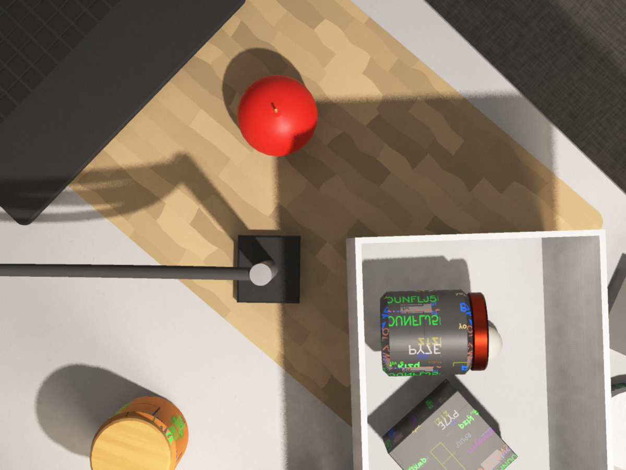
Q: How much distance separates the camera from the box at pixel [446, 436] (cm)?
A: about 99.8 cm
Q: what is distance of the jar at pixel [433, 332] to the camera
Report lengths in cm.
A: about 97.9 cm
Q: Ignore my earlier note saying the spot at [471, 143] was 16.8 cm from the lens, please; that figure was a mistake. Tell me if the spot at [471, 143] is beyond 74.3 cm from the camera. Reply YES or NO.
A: YES
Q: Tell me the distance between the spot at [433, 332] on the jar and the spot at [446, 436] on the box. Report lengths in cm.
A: about 9.9 cm
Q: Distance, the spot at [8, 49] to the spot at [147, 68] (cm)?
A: about 13.9 cm
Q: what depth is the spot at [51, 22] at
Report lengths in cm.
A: about 107.4 cm
